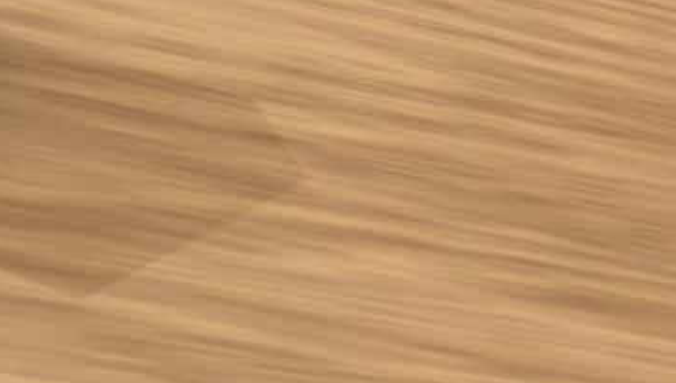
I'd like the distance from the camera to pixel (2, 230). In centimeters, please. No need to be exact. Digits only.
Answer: 25
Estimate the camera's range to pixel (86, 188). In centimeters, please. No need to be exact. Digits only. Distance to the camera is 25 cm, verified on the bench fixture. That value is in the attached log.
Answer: 25
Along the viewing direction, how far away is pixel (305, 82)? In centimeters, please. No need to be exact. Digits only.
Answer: 27
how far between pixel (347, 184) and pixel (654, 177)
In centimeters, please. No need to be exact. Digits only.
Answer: 11
